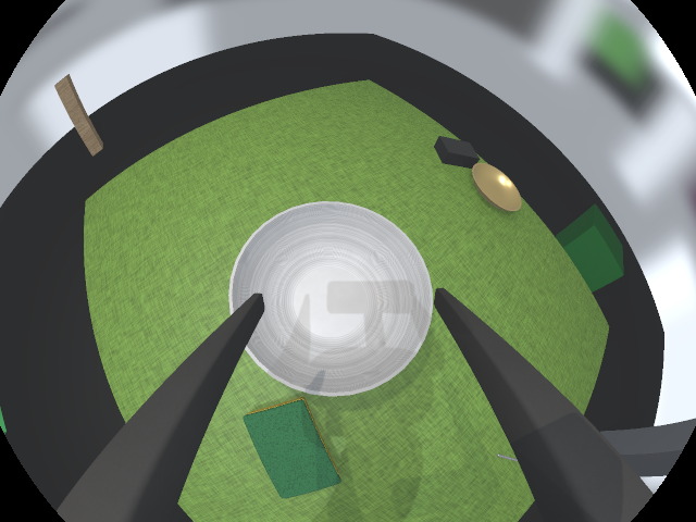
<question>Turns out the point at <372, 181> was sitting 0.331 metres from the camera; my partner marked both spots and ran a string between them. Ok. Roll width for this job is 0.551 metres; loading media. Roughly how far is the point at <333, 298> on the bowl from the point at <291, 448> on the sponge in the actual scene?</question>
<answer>I get 0.152 metres.</answer>
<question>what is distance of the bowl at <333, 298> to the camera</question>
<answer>0.244 metres from the camera.</answer>
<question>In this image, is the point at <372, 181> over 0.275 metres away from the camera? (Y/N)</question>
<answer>Y.</answer>
